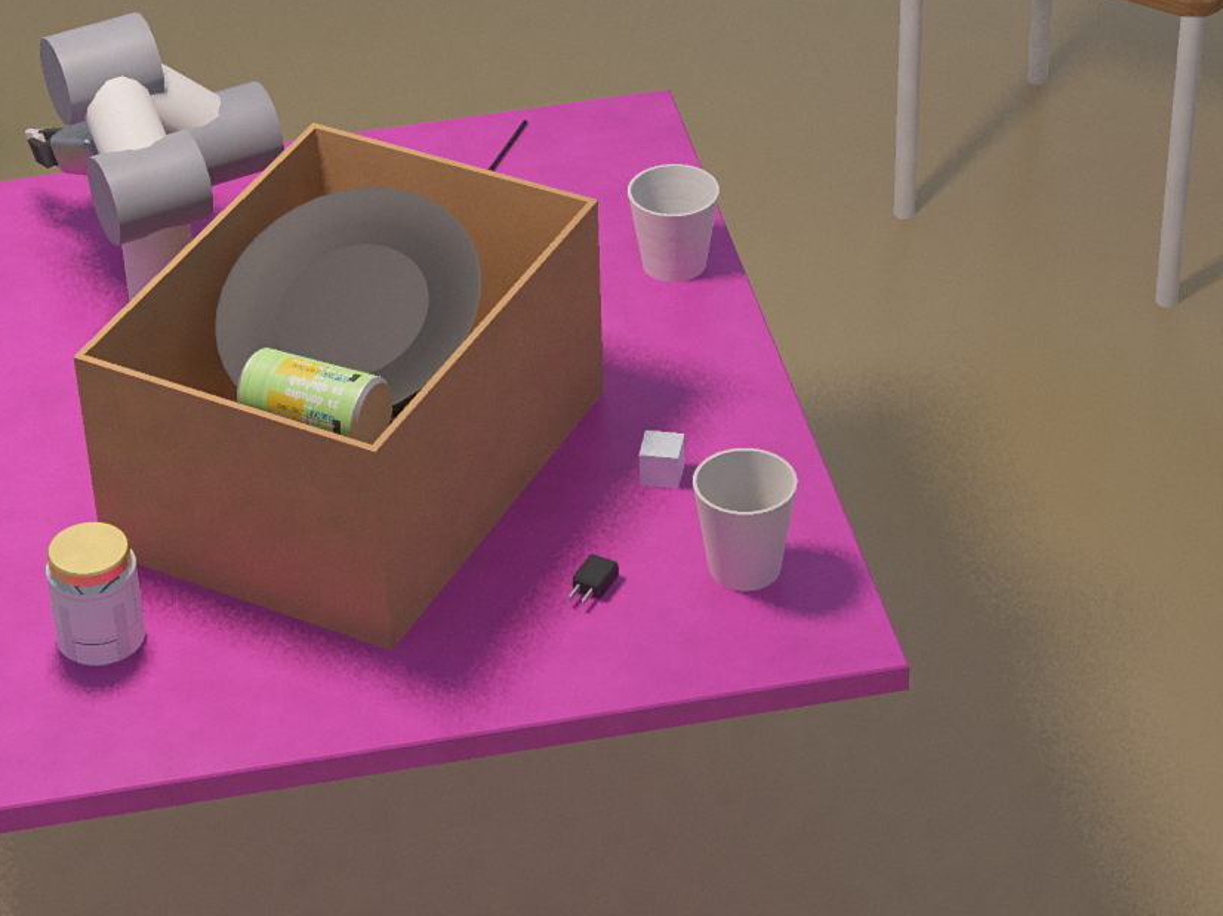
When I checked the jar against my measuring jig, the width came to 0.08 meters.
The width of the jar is 0.08 meters.
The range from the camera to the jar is 3.16 meters.
